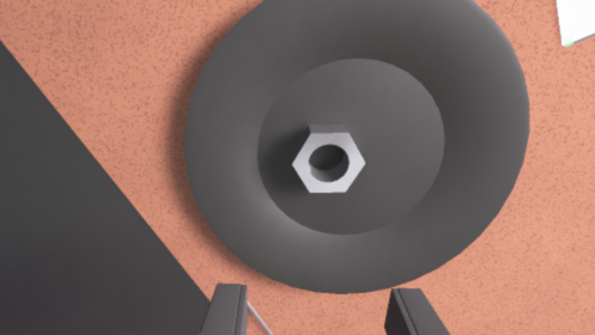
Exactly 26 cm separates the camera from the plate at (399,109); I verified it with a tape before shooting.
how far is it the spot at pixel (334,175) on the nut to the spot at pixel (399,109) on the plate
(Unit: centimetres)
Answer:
6 cm
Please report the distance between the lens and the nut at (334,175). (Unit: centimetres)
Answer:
26 cm
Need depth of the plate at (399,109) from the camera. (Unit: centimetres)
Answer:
26 cm
